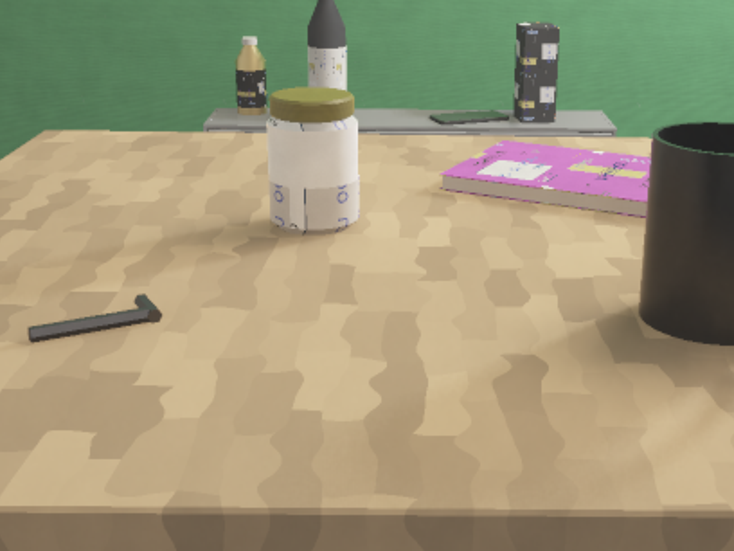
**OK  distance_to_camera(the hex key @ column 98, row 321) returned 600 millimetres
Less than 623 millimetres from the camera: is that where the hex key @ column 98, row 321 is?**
Yes.

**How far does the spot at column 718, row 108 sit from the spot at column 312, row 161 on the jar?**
I get 2427 millimetres.

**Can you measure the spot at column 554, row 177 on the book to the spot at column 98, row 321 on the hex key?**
I get 390 millimetres.

